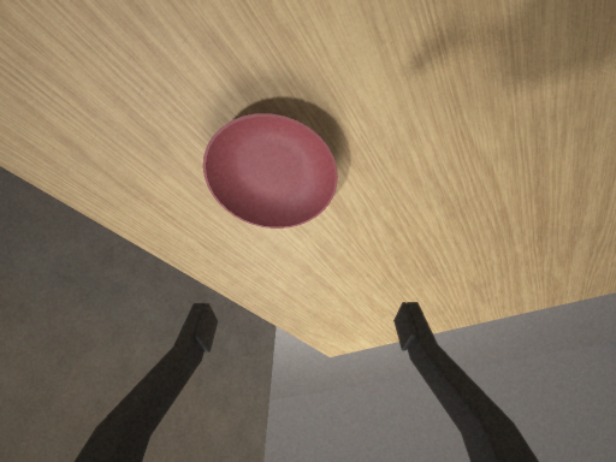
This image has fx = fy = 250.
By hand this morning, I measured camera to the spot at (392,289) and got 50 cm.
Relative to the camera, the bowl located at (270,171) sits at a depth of 30.7 cm.
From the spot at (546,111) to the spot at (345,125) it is 20.6 cm.
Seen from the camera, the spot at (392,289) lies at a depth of 50 cm.
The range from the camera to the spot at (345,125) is 27.2 cm.
